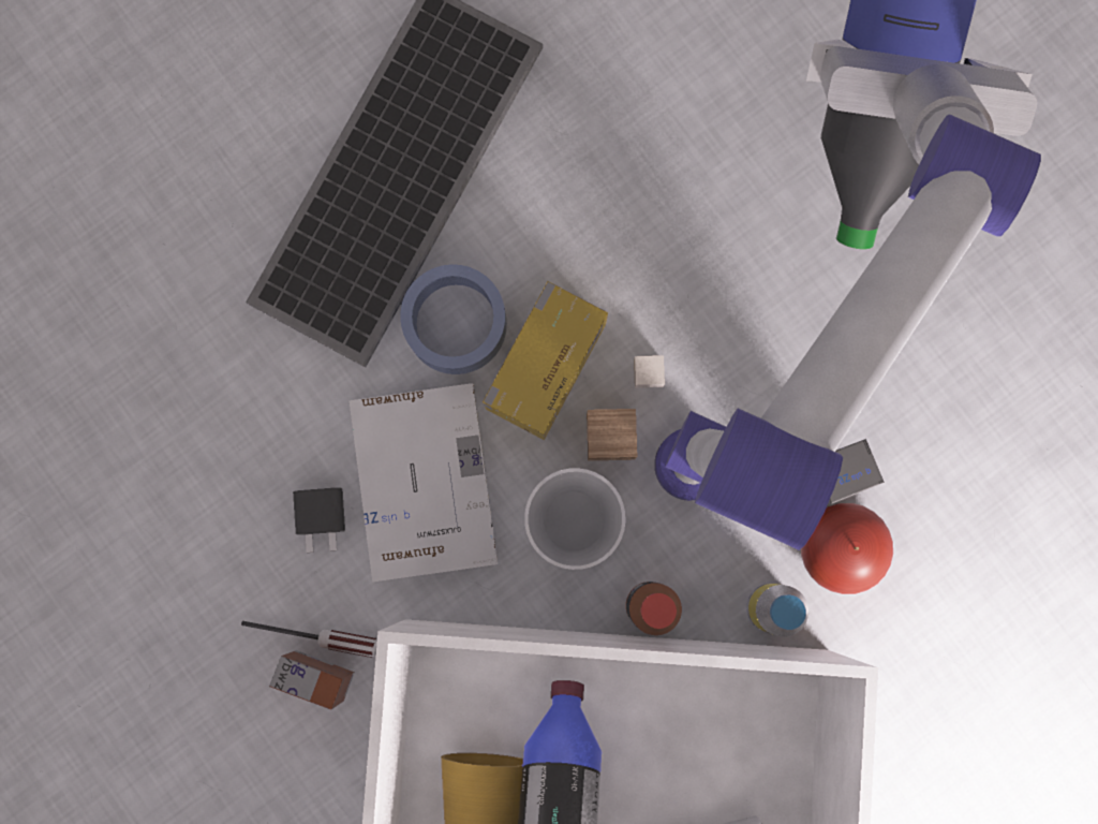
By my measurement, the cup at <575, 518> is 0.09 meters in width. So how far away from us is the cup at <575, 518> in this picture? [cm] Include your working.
True size ≈ 9.0 cm, as given
Edges: (539, 483), (611, 554)
Size in pixels = √((611 - 539)² + (554 - 483)²) = 101 px
Focal length ≈ 1510 px
Depth = focal length · true size / size in pixels = 1510 · 9.0 / 101 = 134.6 cm
